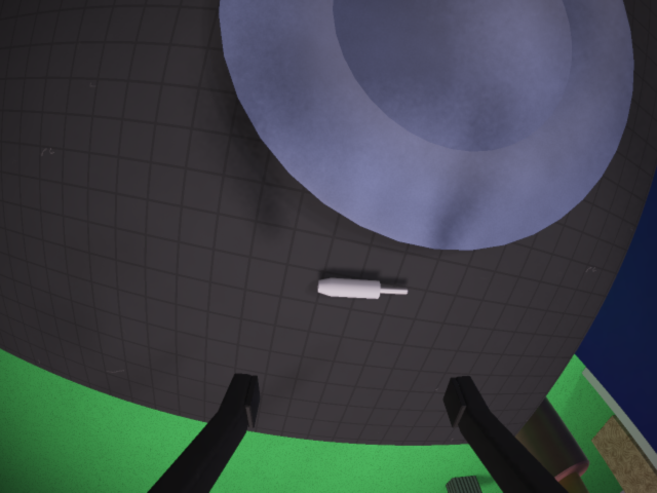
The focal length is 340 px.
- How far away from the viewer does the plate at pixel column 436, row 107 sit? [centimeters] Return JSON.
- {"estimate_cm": 16}
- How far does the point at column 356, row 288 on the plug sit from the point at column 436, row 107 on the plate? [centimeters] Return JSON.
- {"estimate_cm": 10.8}
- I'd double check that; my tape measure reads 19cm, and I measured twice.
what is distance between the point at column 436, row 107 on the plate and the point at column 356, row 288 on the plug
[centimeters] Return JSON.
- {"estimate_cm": 19}
